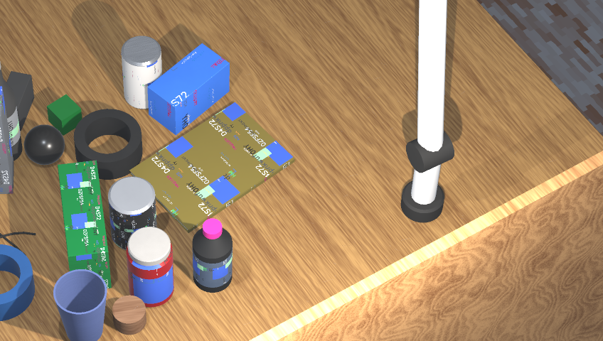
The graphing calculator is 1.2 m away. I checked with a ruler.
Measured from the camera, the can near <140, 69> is 3 m away.
